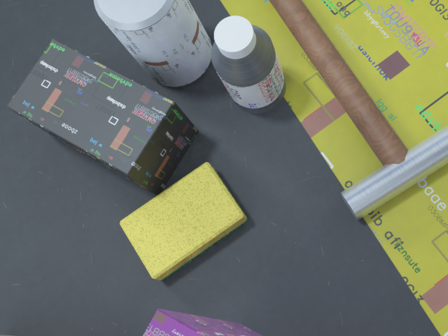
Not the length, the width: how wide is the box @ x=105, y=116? 7 cm or so.
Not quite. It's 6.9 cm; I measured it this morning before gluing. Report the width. The answer is 6.9 cm.
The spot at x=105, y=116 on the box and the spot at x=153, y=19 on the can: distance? Straight line: 8.8 cm.
